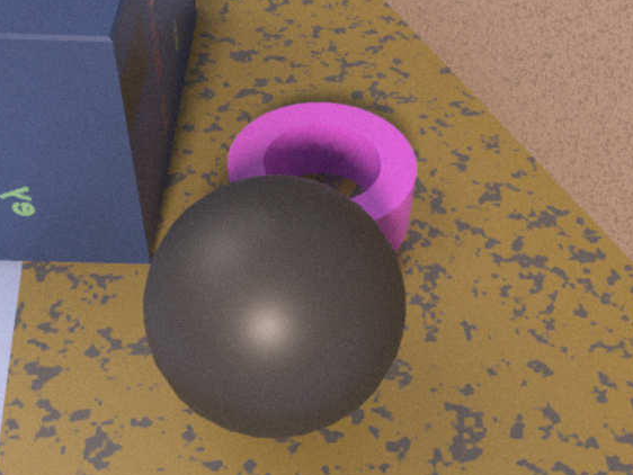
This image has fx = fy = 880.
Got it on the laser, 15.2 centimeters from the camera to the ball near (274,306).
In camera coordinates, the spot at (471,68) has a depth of 26.6 centimeters.
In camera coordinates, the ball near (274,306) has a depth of 15.2 centimeters.
